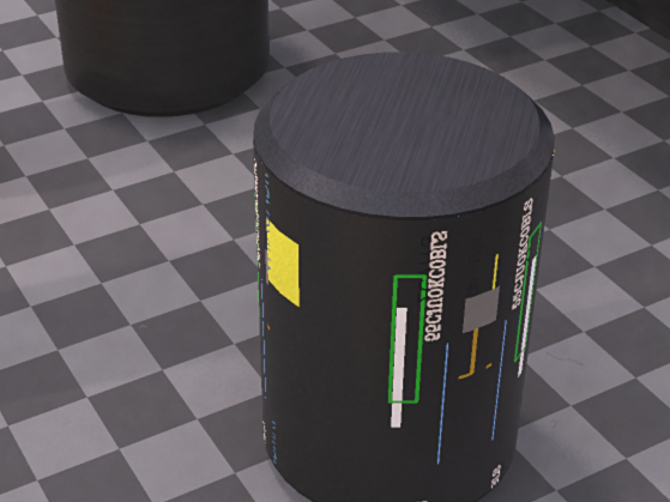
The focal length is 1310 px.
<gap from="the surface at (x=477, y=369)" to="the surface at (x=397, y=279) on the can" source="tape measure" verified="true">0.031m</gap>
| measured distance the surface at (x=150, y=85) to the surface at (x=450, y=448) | 0.183m |
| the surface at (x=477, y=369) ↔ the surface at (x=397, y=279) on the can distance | 0.031m |
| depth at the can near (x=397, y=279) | 0.239m |
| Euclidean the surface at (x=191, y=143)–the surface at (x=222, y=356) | 0.101m |
